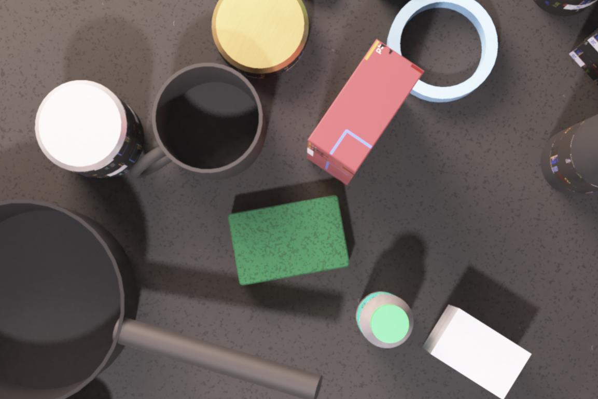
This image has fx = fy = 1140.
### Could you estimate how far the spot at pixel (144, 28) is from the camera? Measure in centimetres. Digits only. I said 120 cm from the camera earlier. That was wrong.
103.2

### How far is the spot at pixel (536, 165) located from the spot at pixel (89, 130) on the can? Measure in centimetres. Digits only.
39.7

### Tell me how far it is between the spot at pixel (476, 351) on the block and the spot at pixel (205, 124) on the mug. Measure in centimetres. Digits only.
31

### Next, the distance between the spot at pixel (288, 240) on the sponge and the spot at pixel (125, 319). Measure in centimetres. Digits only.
15.7

